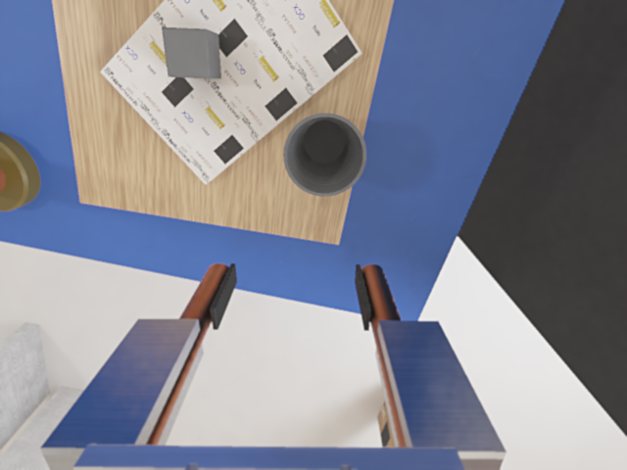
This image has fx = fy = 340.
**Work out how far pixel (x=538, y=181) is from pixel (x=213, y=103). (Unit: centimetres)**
57.8 cm

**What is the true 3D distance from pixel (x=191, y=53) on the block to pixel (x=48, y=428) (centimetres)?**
206.7 cm

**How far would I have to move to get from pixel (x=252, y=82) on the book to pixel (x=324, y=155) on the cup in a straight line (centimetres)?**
10 cm

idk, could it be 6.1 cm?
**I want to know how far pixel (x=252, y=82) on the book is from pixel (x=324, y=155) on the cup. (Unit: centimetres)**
10 cm

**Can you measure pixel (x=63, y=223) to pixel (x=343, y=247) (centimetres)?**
34 cm

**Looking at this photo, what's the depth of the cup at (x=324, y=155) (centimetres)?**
35.8 cm

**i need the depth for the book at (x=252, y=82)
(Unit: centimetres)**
32.4 cm

